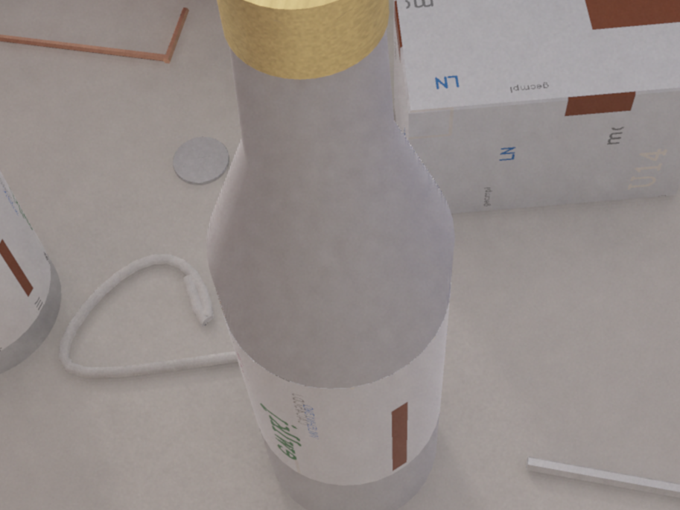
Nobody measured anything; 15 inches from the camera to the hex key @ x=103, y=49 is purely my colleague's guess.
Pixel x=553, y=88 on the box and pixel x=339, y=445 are 5.9 inches apart.
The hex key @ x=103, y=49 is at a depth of 18.3 inches.
